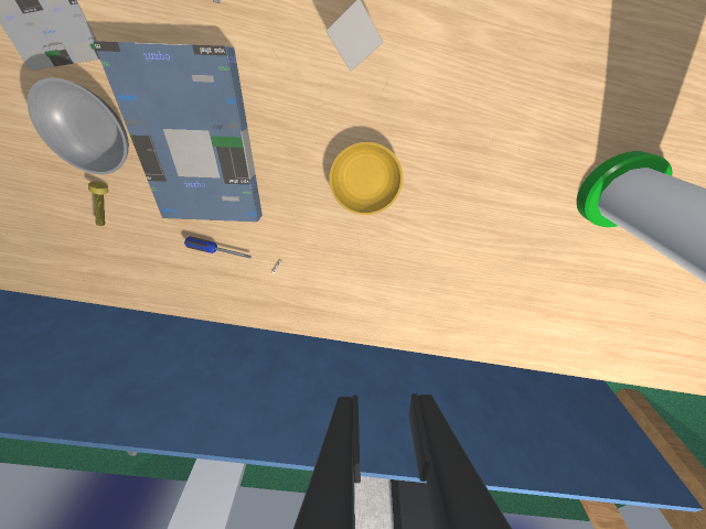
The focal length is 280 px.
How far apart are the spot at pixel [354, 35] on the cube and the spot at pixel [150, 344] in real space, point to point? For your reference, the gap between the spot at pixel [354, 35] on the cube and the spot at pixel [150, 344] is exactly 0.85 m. 0.85 m
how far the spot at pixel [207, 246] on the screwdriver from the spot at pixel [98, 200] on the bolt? 0.16 m
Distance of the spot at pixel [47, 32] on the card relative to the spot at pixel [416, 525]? 2.025 m
